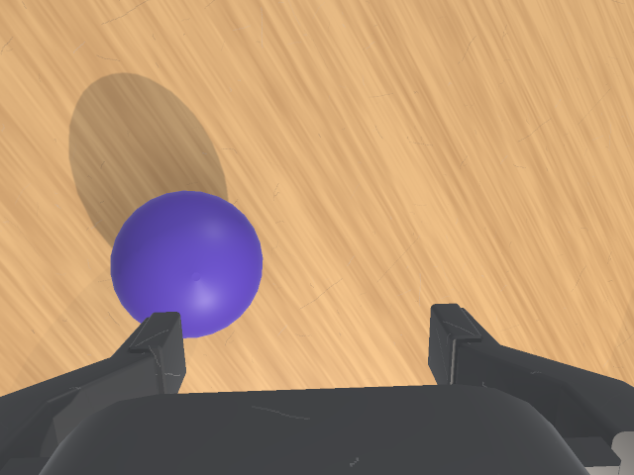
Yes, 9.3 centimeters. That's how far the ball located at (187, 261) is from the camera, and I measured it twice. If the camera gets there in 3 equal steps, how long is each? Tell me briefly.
That comes to 3.1 centimeters.

